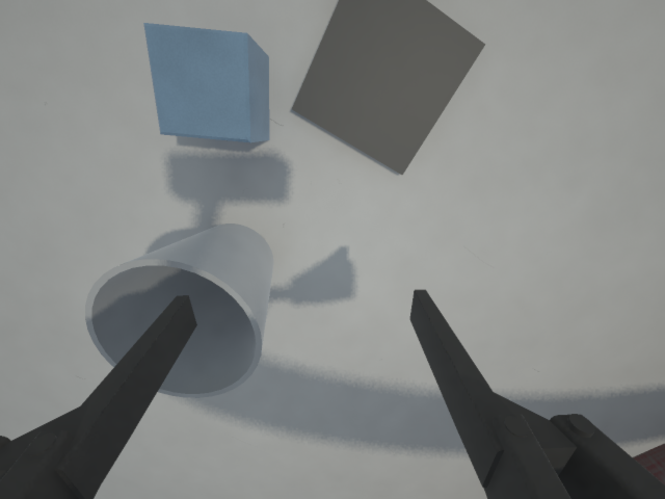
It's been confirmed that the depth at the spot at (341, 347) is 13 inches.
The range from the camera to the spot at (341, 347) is 13 inches.
